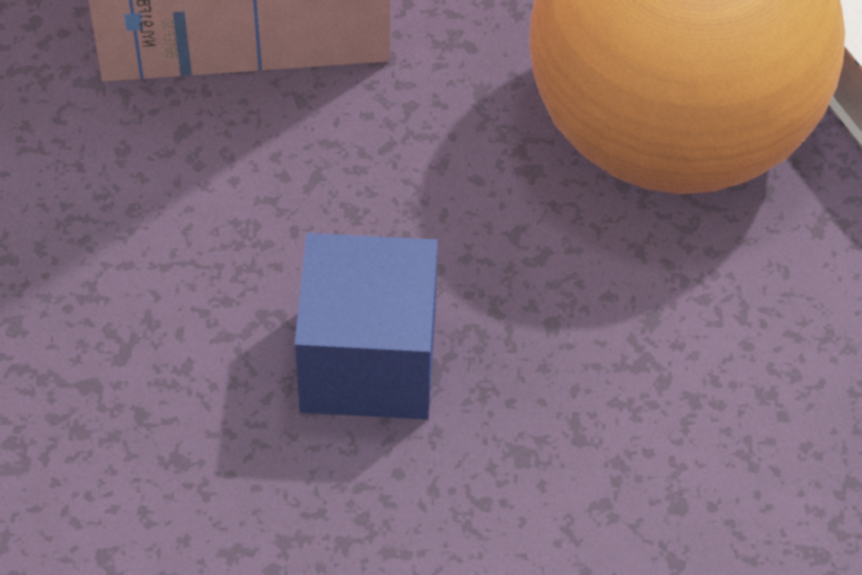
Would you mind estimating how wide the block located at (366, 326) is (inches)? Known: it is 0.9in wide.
0.9
